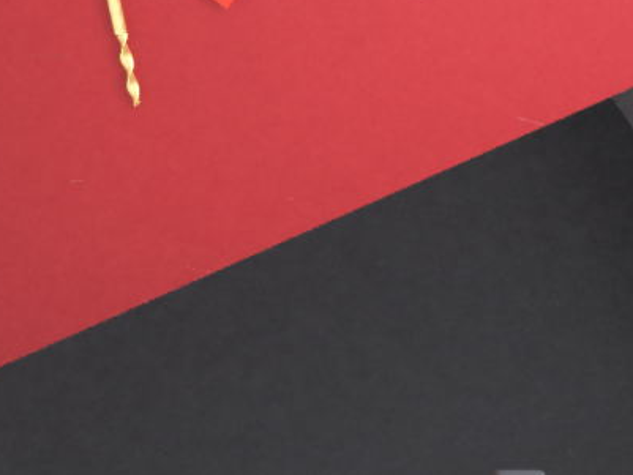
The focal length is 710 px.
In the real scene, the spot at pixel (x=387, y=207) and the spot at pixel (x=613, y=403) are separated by 15.9 in, point to point.
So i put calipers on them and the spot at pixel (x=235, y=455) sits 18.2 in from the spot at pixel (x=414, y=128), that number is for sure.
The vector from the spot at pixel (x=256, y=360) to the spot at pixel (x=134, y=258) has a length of 15.2 in.
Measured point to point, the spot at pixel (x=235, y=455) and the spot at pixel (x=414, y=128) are 18.2 in apart.
